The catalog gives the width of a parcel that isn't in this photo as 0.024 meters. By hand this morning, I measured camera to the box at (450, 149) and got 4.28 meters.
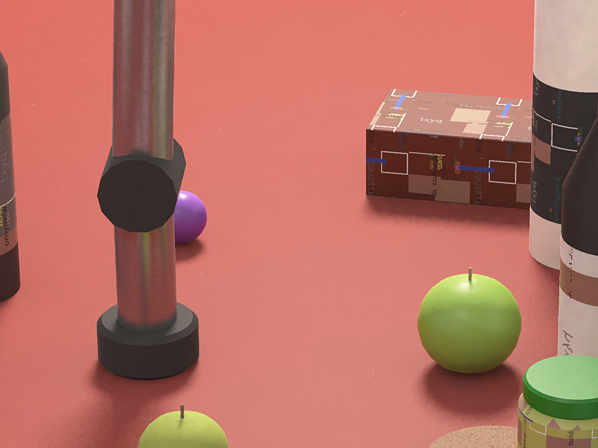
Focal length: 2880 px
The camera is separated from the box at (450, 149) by 4.28 meters.
